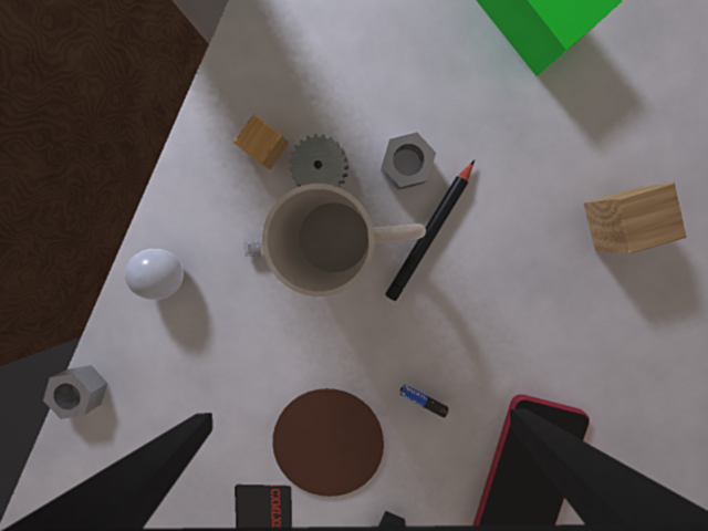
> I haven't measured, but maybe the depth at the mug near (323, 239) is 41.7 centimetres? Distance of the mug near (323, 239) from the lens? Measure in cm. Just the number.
30.6
